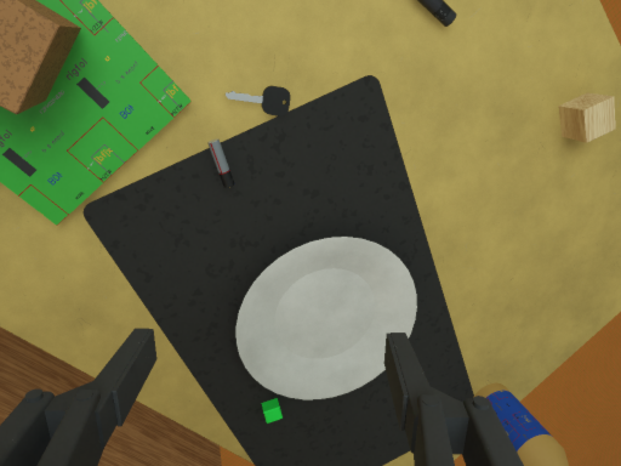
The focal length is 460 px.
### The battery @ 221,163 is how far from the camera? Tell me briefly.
Somewhere near 0.42 m.

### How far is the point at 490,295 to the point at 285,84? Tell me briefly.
That's roughly 0.363 m.

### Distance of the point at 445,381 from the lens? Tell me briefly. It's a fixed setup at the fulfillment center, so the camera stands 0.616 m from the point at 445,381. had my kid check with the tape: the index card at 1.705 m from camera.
You said it's 0.616 m.

